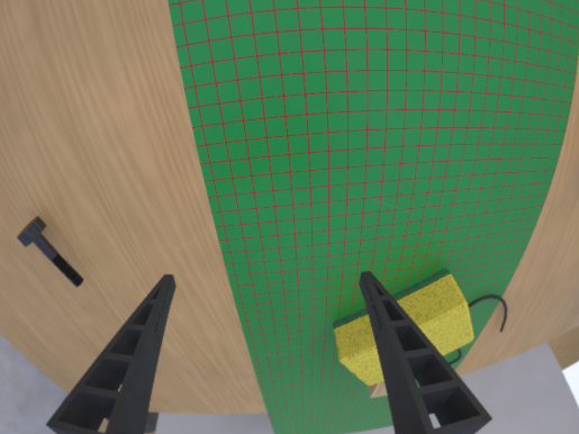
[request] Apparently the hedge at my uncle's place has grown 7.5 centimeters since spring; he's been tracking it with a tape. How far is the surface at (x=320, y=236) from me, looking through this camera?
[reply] 20.9 centimeters
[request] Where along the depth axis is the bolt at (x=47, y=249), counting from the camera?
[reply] 18.3 centimeters
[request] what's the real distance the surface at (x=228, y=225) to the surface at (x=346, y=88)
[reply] 10.9 centimeters
